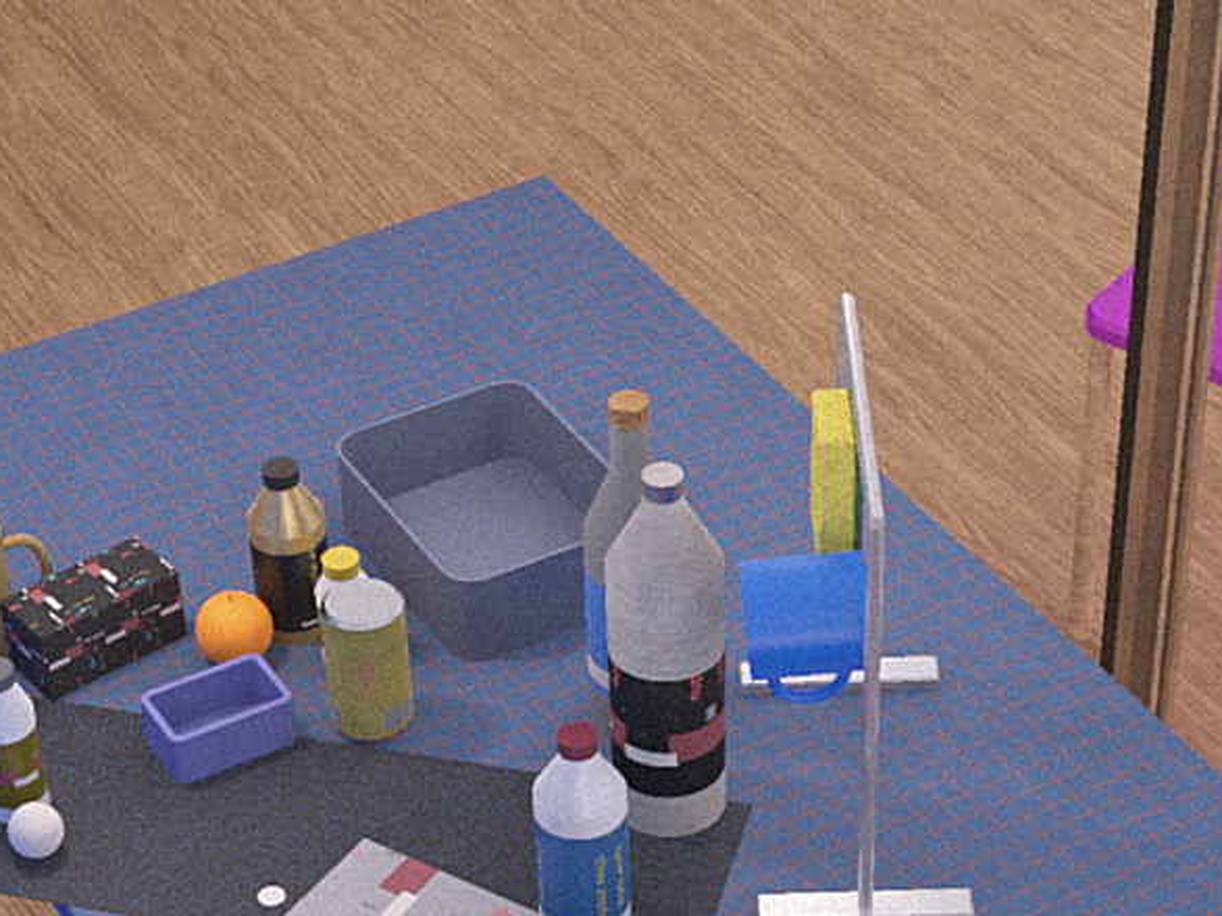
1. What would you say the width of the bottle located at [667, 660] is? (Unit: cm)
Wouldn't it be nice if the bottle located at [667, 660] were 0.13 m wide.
About 8 cm
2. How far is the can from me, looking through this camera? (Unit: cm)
About 263 cm
